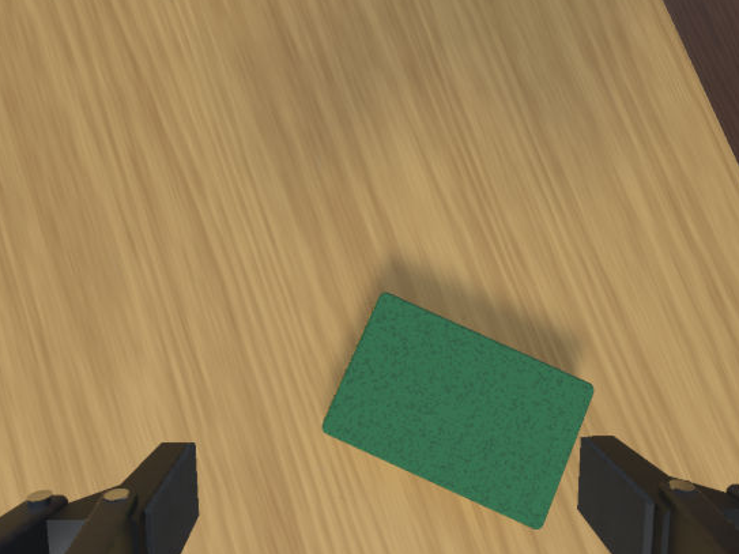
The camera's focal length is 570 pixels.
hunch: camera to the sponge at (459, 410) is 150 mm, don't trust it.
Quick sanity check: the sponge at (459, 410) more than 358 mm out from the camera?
No.
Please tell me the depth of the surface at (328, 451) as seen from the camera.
Approx. 280 mm.
